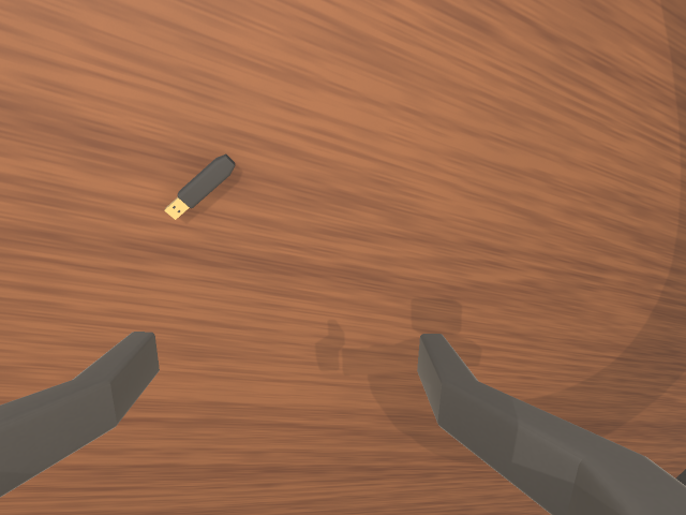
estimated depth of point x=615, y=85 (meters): 0.263
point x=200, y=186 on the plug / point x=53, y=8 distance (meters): 0.1
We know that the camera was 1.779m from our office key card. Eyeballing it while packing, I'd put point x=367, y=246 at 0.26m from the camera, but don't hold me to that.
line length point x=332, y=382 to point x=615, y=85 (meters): 0.309
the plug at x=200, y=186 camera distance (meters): 0.22
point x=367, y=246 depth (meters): 0.277
